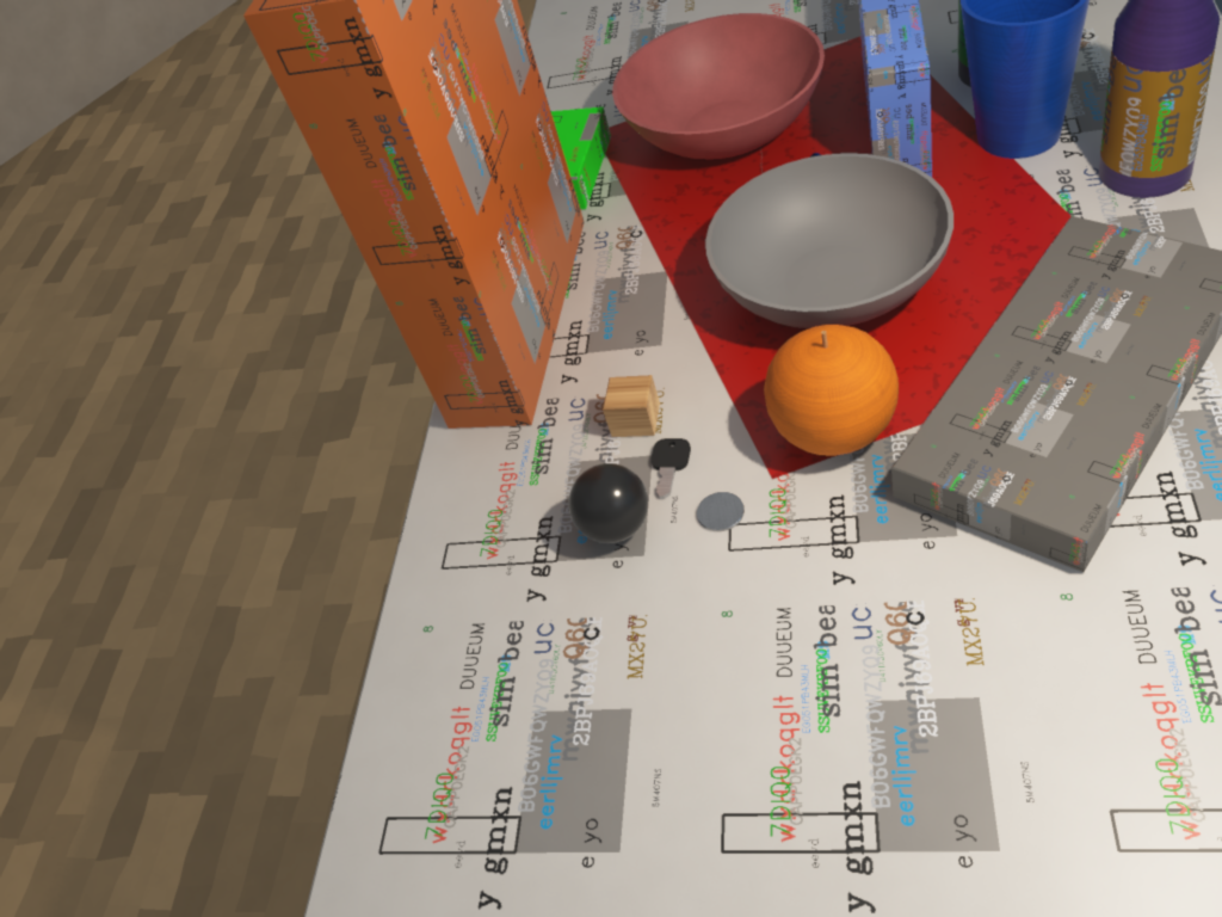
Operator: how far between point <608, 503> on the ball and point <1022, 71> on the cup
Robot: 376 mm.
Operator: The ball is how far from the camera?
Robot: 587 mm.
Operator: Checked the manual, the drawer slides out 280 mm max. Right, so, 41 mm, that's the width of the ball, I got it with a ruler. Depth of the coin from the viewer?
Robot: 611 mm.
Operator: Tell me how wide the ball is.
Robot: 41 mm.
